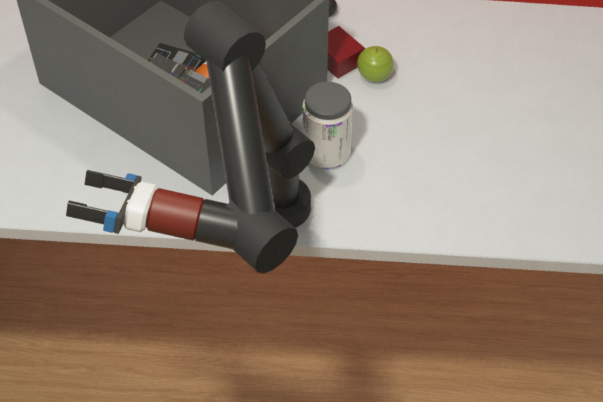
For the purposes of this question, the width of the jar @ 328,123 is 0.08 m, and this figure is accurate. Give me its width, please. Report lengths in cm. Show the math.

True size = 8.0 cm, as given
No estimate is needed, so the answer is 8.0 cm.
